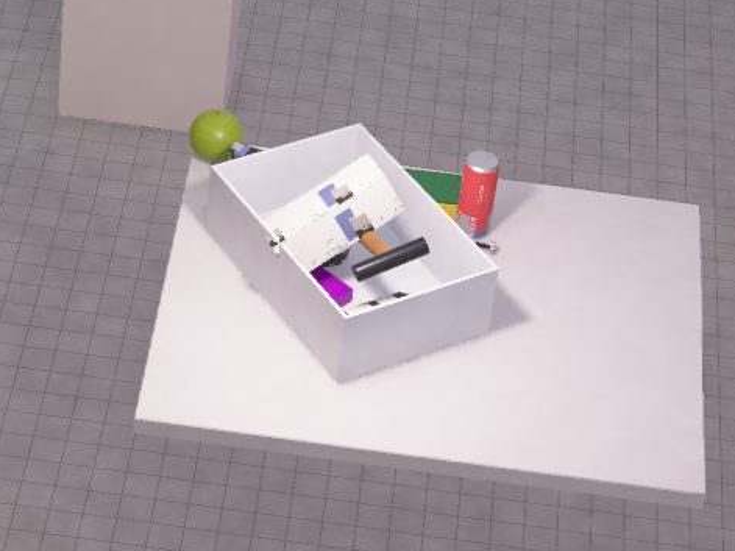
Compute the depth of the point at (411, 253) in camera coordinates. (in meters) 3.98 m.
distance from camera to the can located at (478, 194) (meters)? 4.2 m.
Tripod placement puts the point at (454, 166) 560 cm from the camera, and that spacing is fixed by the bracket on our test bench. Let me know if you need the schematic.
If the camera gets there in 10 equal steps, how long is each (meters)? 0.56 m.
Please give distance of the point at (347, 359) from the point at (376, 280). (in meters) 0.23 m.
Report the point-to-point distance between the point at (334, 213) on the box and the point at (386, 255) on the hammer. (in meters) 0.11 m.
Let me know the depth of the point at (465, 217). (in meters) 4.24 m.
